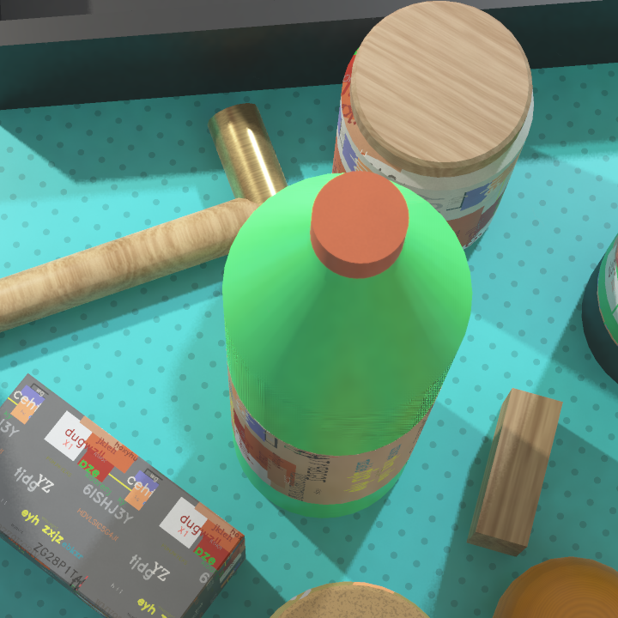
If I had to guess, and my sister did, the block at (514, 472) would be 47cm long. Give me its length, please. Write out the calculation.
Distance ~ 78.1 cm
Opposite edges: (495, 550), (535, 394)
Size in the image = sqrt((535 - 495)**2 + (550 - 394)**2) = 161 px
Focal length ~ 1680 px
Real size = distance * size in the image / focal length = 78.1 * 161 / 1680 = 7.5 cm
